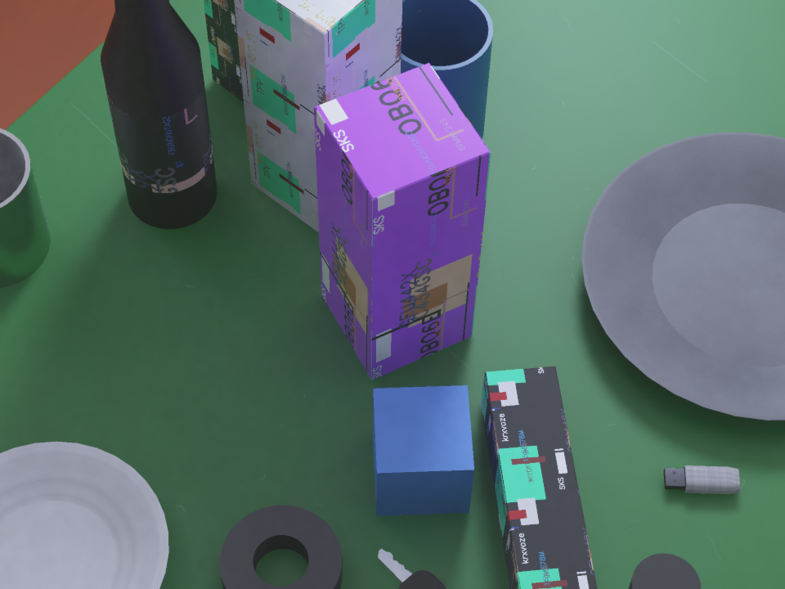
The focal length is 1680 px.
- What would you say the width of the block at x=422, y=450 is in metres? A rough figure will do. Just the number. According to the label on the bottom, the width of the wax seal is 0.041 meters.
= 0.06
